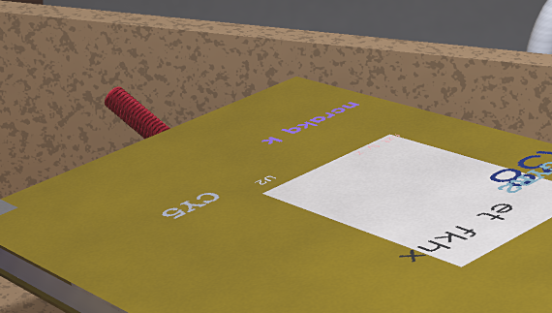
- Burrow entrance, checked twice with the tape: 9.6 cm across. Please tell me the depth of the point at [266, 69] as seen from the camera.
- 51 cm.
